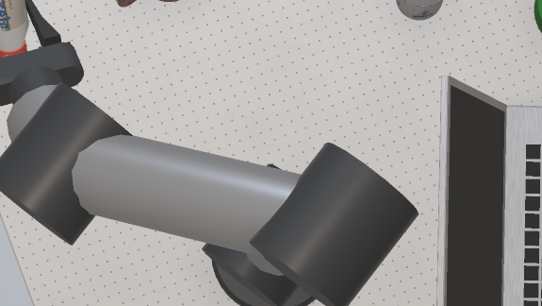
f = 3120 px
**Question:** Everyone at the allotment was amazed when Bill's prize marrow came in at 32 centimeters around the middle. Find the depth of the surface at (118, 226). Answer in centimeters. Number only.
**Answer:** 342

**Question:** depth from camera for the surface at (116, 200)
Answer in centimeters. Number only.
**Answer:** 285

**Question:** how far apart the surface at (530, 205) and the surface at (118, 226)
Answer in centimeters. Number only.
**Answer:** 45

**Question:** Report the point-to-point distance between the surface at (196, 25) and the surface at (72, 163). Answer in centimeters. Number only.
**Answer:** 61

